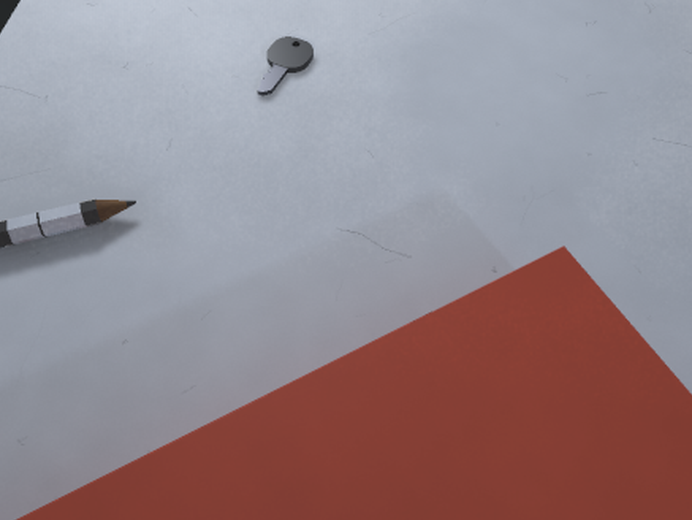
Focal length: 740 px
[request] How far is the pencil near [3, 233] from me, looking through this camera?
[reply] approx. 281 mm
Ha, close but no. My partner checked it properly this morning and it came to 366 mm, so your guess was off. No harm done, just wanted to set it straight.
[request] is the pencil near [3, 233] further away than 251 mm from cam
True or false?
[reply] true
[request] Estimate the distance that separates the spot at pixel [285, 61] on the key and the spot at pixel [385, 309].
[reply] approx. 180 mm
